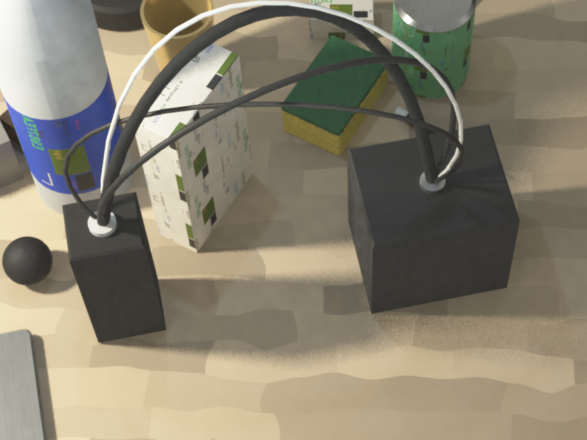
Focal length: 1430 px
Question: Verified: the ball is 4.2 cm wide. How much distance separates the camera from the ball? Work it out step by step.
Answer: True size ≈ 4.2 cm, as given
Endpoints: (2, 260), (52, 260)
Size in pixels = 52 - 2 = 50 px
Depth = focal length · true size / size in pixels = 1430 · 4.2 / 50 = 120.1 cm
